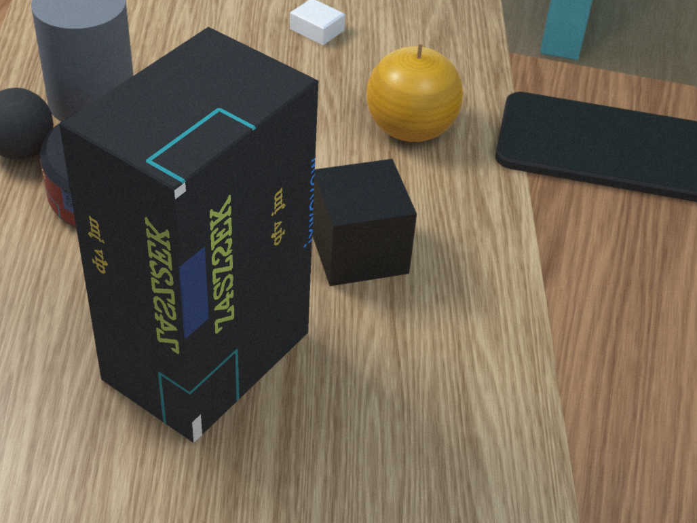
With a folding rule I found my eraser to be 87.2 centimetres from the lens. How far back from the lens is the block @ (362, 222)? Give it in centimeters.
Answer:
60.1
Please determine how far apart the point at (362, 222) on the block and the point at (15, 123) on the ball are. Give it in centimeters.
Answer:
21.7
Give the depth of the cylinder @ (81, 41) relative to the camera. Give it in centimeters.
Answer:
66.9
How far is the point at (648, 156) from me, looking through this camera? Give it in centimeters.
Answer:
71
